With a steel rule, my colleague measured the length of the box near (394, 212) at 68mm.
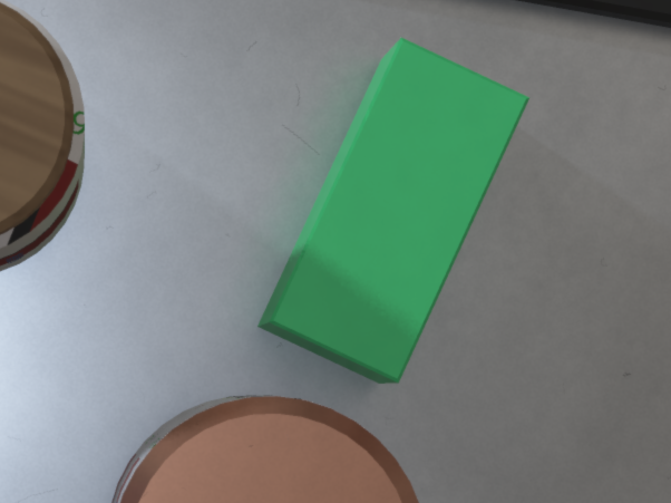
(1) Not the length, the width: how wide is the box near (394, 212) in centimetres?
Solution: 3.1 centimetres
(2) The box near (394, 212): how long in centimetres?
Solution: 6.8 centimetres
